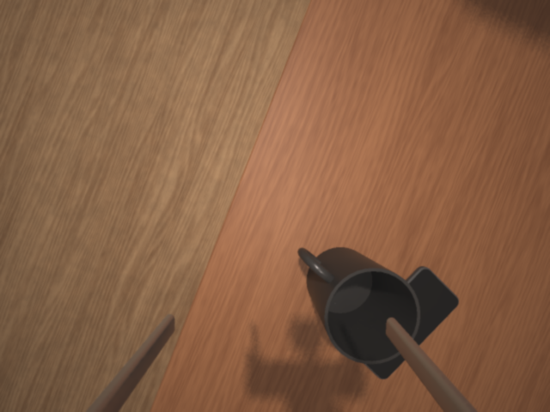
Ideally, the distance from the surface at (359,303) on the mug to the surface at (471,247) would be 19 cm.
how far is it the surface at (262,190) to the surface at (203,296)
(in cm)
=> Approximately 16 cm.
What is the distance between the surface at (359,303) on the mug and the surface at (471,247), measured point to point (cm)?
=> Approximately 17.3 cm.
